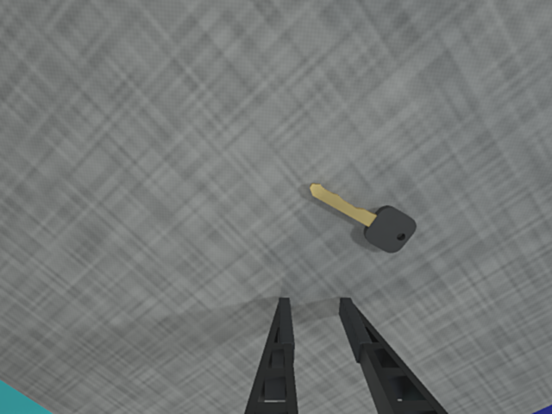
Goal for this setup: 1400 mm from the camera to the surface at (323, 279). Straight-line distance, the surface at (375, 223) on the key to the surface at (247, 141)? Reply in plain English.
The Euclidean distance from the surface at (375, 223) on the key to the surface at (247, 141) measures 69 mm.
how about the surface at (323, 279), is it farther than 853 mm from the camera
no
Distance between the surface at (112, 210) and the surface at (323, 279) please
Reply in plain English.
The vector from the surface at (112, 210) to the surface at (323, 279) has a length of 109 mm.
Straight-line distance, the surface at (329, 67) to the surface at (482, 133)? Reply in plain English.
Between the surface at (329, 67) and the surface at (482, 133), the distance is 71 mm.
